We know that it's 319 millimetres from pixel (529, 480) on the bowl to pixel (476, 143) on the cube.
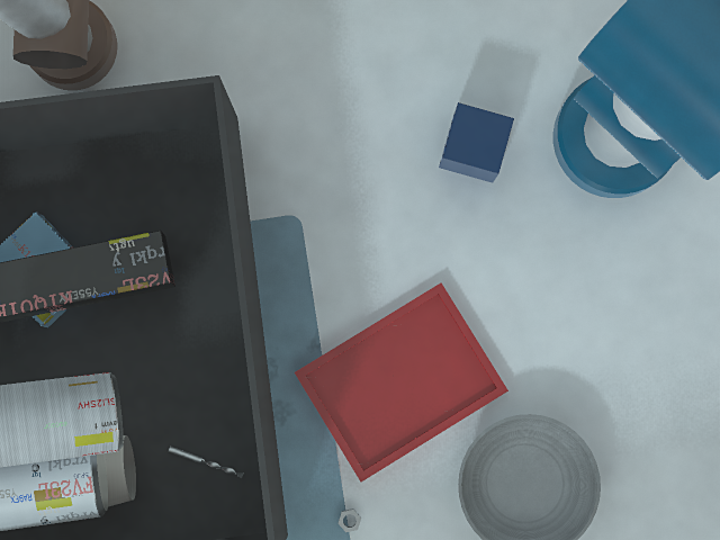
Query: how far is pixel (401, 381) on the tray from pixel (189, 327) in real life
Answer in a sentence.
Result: I get 206 millimetres.
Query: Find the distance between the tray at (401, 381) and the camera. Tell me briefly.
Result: 1223 millimetres from the camera.
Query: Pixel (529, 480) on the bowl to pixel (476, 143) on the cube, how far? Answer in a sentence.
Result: I get 319 millimetres.
